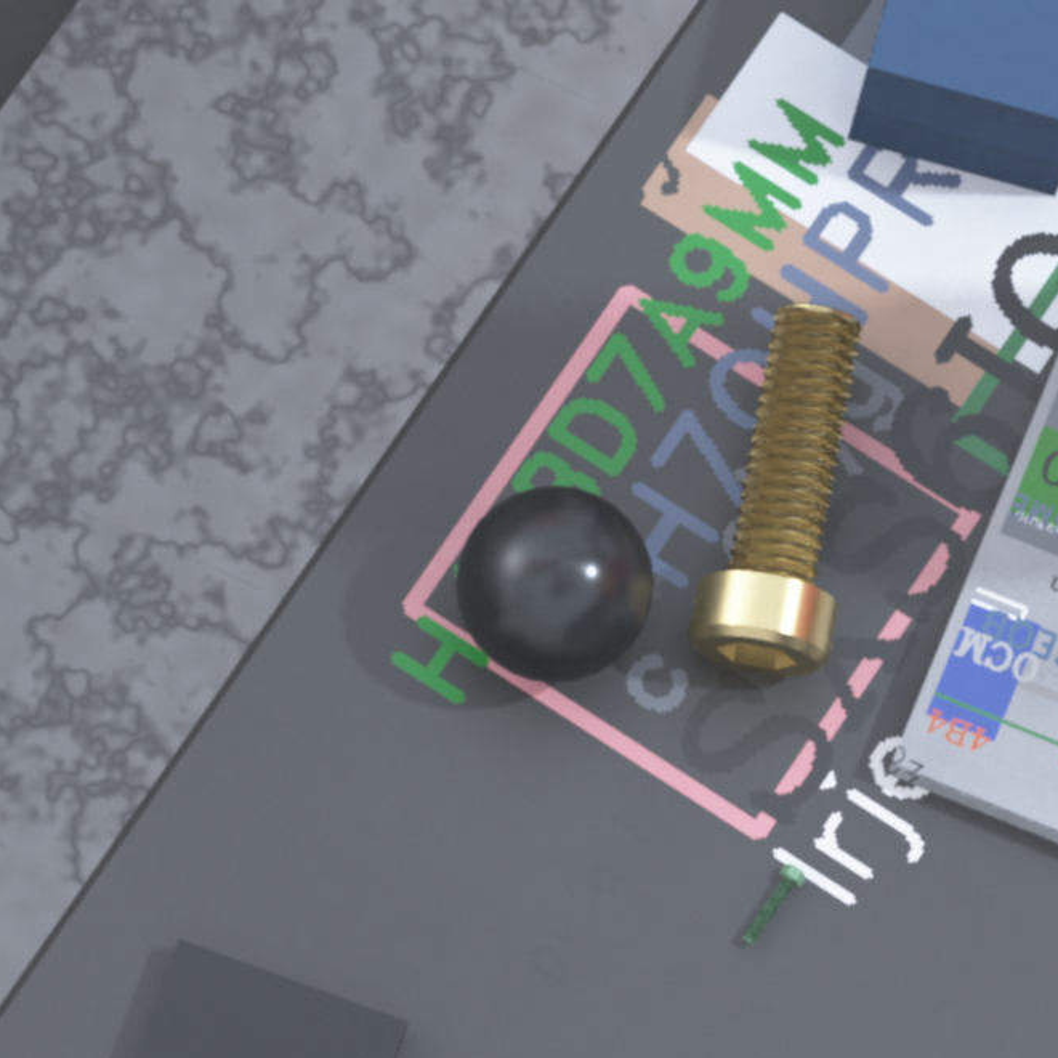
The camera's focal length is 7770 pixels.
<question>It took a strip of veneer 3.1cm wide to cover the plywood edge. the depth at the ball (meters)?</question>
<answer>1.66</answer>
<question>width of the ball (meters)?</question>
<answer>0.04</answer>
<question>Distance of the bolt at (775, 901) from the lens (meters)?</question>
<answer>1.68</answer>
